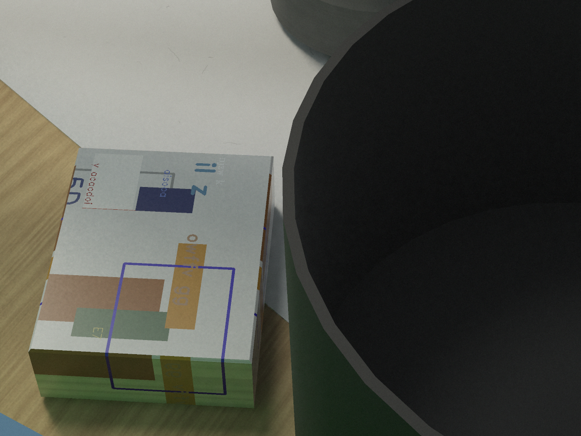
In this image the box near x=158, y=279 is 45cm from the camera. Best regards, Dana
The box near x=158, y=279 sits 45cm from the camera.
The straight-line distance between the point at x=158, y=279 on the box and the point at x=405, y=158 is 10cm.
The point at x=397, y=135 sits 44.2cm from the camera.
